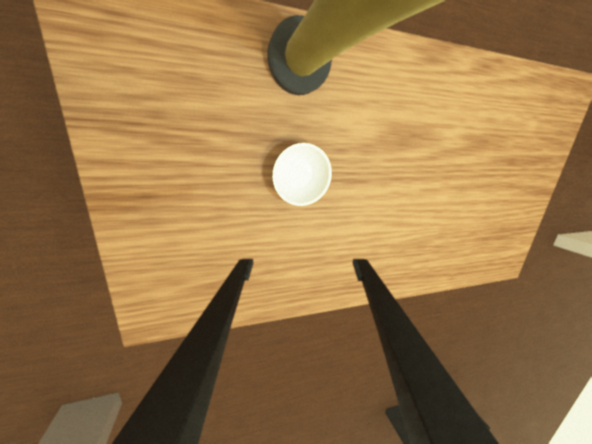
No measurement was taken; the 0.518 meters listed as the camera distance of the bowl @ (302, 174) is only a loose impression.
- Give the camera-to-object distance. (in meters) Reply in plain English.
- 0.38 meters.
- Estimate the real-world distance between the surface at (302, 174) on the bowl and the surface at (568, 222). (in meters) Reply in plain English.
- ~2.478 meters
